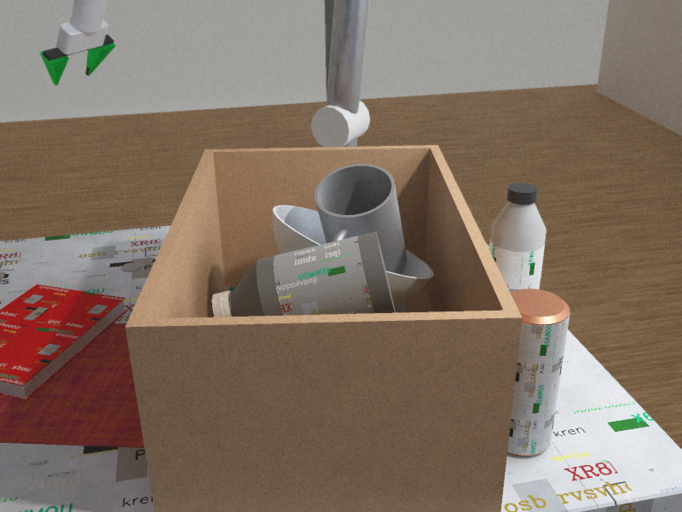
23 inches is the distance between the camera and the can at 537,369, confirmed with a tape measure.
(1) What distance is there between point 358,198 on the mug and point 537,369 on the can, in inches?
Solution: about 10.7 inches
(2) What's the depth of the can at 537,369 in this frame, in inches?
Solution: 23 inches
